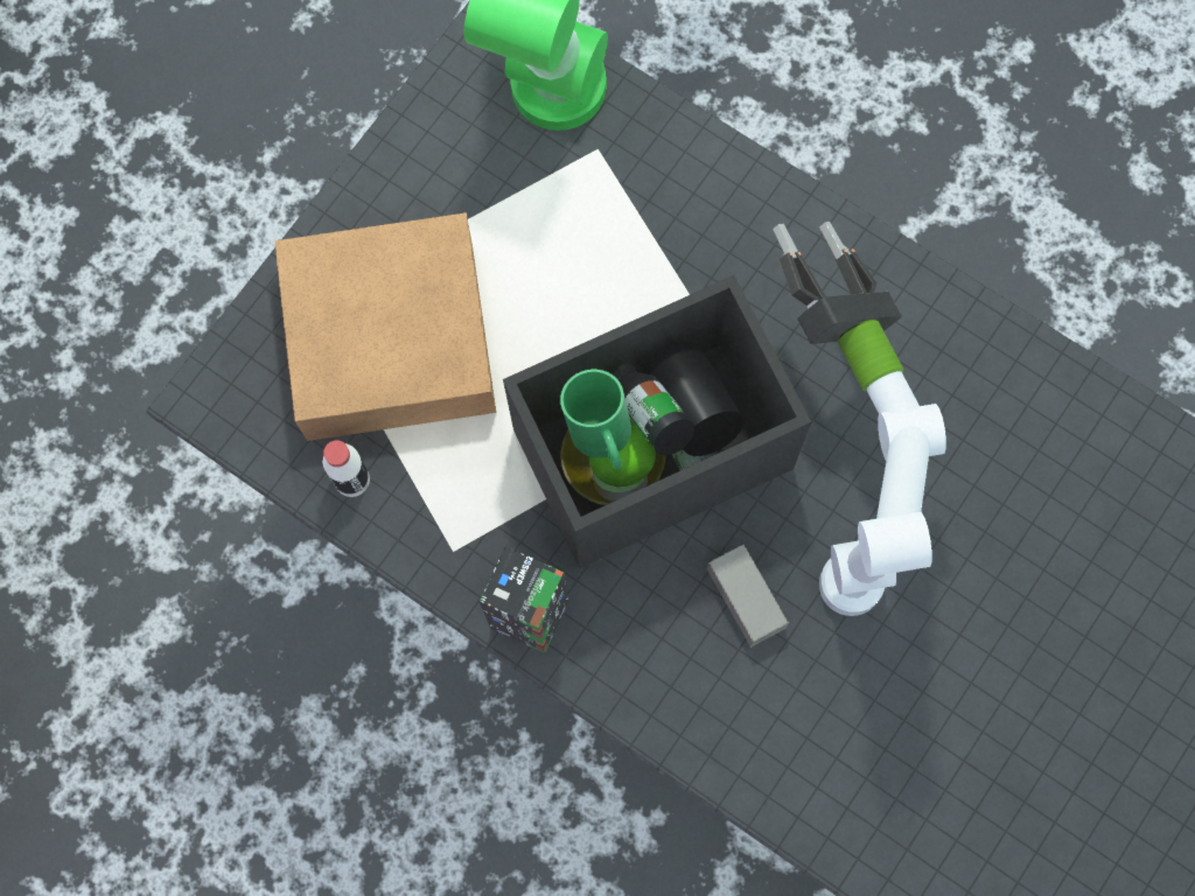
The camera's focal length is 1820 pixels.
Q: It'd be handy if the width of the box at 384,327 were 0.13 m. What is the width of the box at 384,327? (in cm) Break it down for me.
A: Depth ≈ 226.6 cm
Opposite edges: (286, 341), (481, 313)
Size in pixels = √((481 − 286)² + (341 − 313)²) = 197 px
True size = depth × size in pixels / focal length = 226.6 × 197 / 1820 = 24.5 cm
